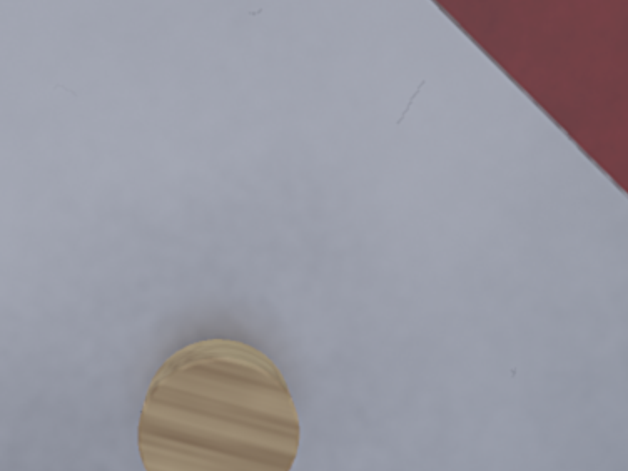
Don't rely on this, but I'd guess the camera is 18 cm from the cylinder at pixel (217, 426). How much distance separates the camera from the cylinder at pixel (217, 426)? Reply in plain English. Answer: The cylinder at pixel (217, 426) is at a depth of 20.1 cm.
